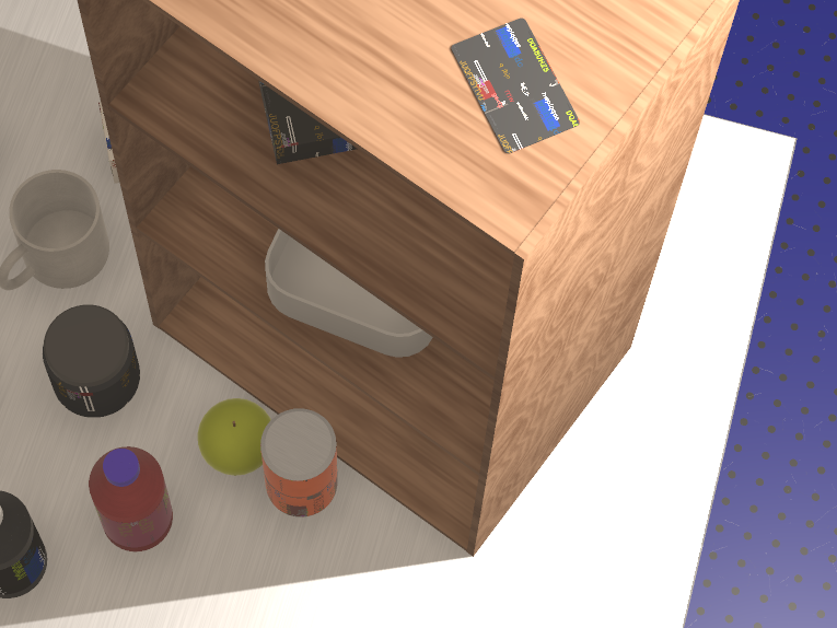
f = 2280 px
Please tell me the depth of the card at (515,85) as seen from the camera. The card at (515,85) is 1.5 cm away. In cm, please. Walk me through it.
1.5 cm can't be right, so I'll go by the picture.
Actual size ≈ 5.3 cm
Edge pixels: (480, 103), (550, 67)
Size in the image = sqrt((550 - 480)^2 + (103 - 67)^2) = 79 px
Depth = focal length * actual size / size in the image = 2280 * 5.3 / 79 = 153.0 cm
